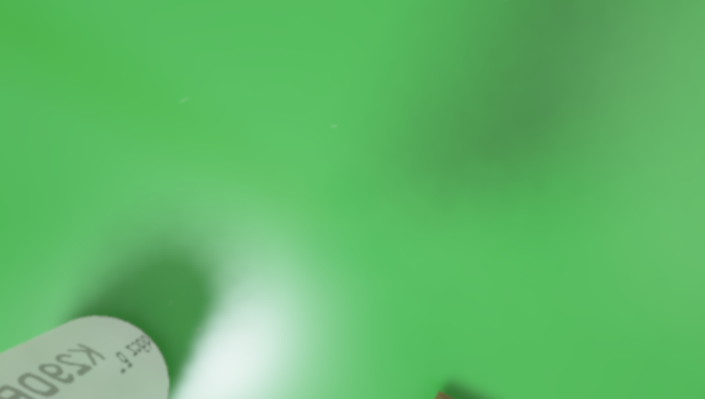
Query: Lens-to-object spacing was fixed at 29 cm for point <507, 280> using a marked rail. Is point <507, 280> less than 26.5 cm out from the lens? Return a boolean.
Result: false
